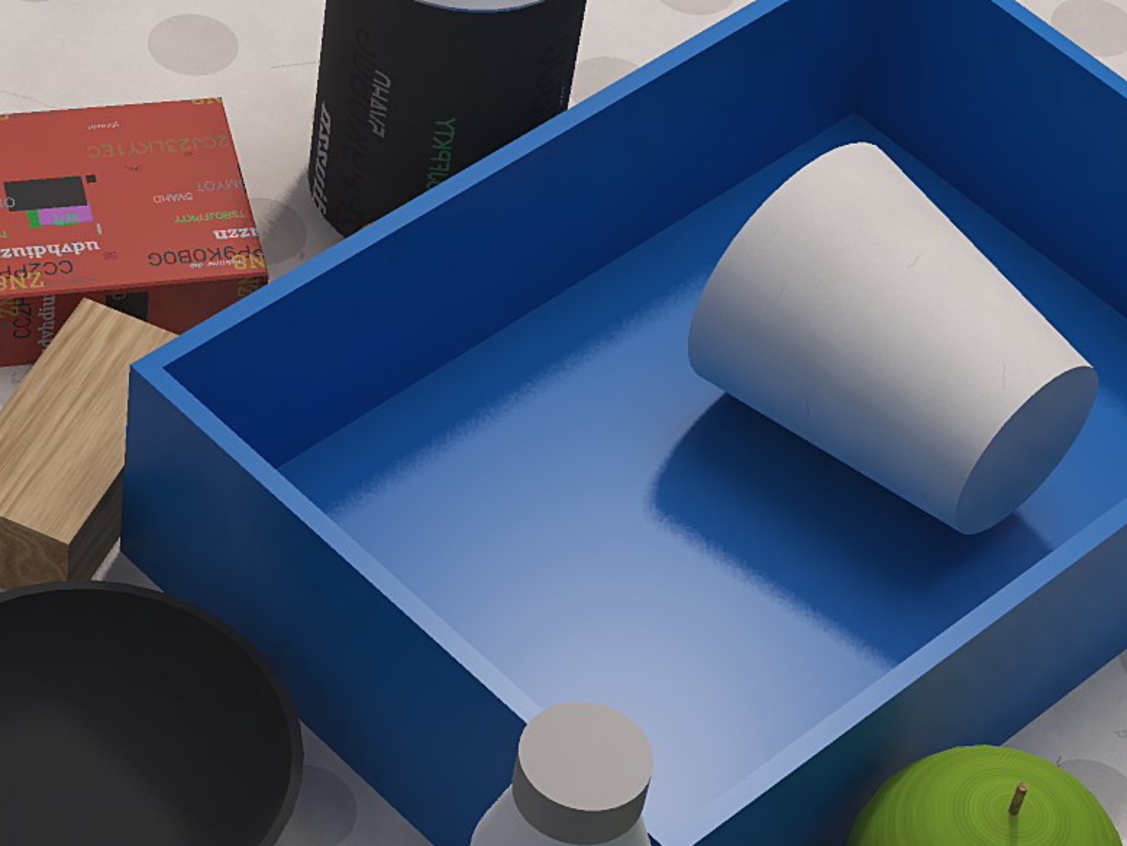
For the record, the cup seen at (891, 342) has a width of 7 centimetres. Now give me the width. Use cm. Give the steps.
Real size = 7.0 cm (as stated)
Answer: 7.0 cm
